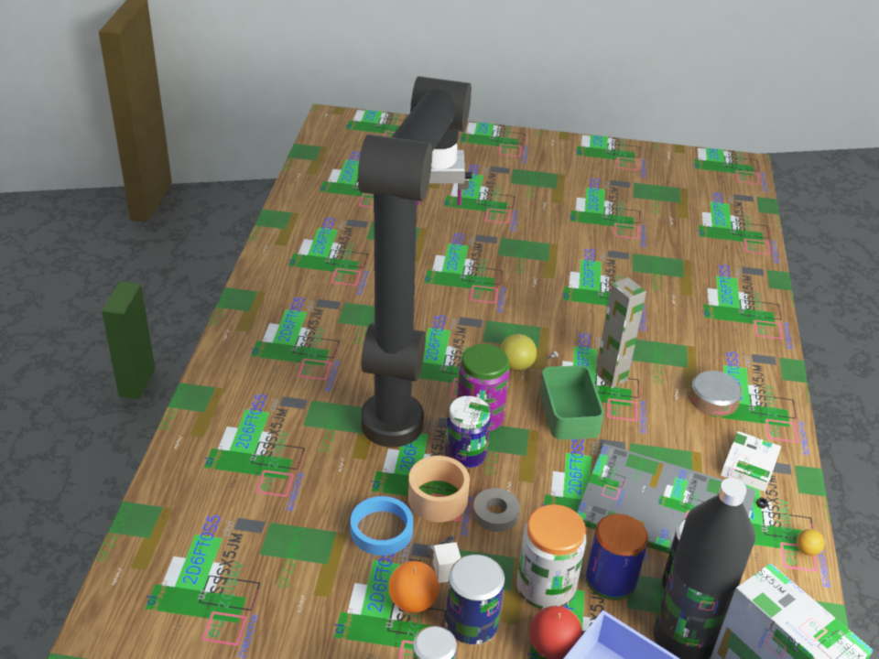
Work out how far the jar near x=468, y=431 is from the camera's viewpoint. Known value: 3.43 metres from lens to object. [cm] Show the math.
Distance from the camera = 343.0 cm (from the question)
So the depth is 343.0 cm.
